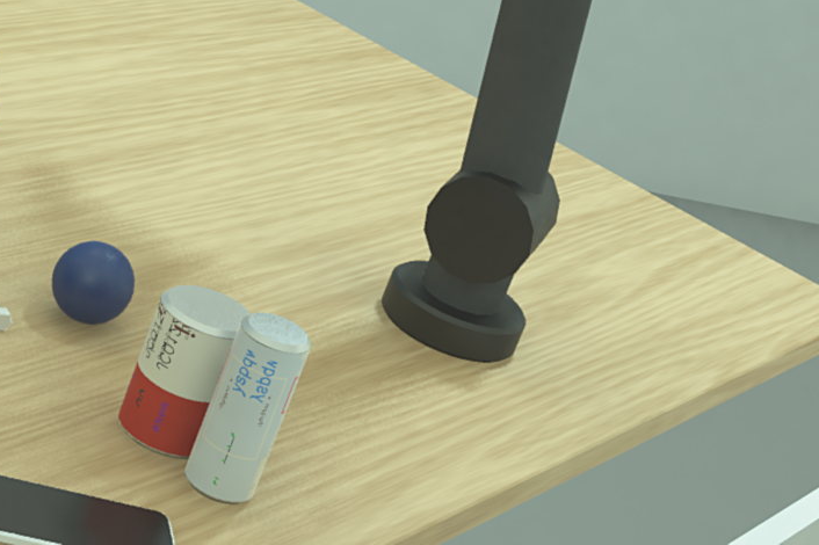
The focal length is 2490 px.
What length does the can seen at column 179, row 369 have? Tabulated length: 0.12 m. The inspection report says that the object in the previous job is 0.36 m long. 0.12 m
